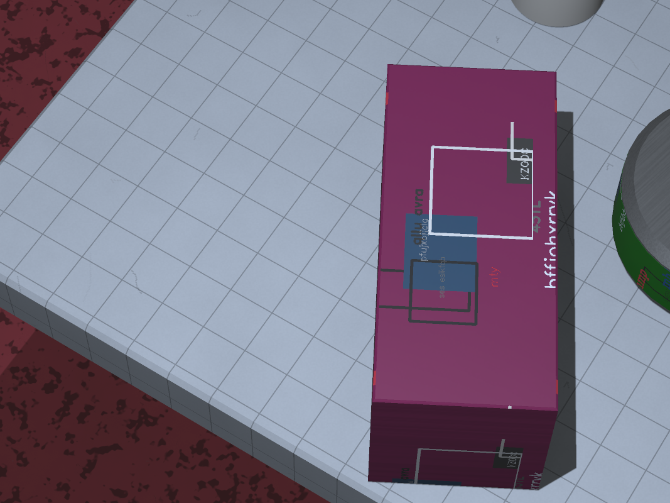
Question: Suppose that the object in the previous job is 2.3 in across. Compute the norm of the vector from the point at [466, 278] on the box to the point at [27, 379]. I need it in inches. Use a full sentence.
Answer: Between the point at [466, 278] on the box and the point at [27, 379], the distance is 43.8 in.

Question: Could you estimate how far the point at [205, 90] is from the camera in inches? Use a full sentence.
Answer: The point at [205, 90] has a depth from the camera of 31 in.

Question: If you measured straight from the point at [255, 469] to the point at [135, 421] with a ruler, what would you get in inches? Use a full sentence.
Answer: Taking depth into account, the point at [255, 469] and the point at [135, 421] are 4.4 in apart.

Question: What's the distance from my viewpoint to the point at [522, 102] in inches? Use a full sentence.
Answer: The range from the camera to the point at [522, 102] is 27.7 in.

